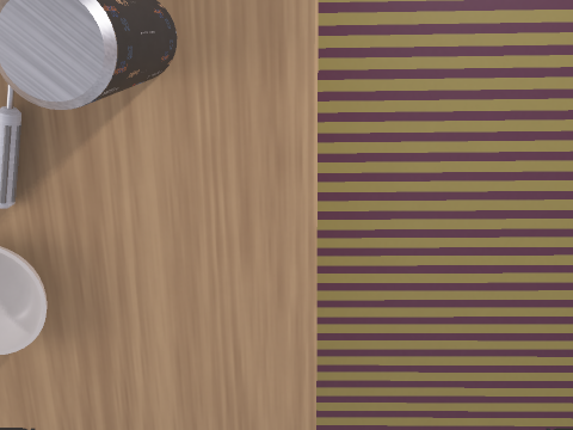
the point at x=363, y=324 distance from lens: 1348mm
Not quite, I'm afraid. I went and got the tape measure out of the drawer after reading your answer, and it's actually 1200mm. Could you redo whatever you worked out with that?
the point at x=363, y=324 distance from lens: 1200mm
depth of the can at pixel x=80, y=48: 213mm
